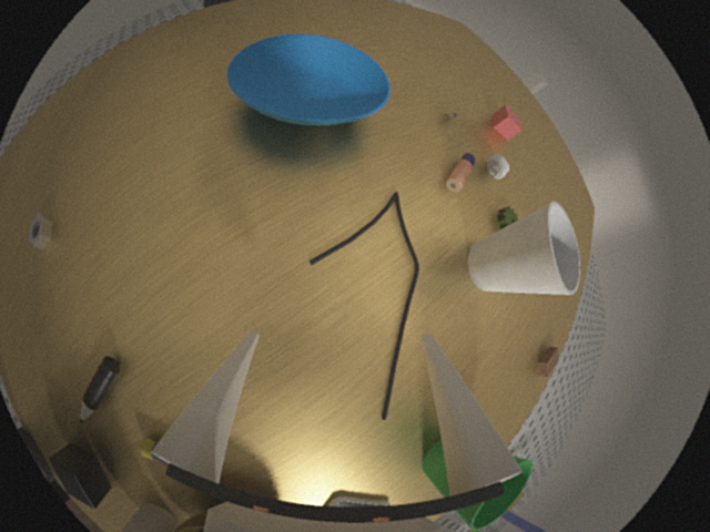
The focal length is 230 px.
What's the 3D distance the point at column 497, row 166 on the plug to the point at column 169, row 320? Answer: 0.405m
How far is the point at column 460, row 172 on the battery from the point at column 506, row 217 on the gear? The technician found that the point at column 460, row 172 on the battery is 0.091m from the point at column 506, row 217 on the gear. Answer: 0.091m
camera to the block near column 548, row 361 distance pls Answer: 0.248m
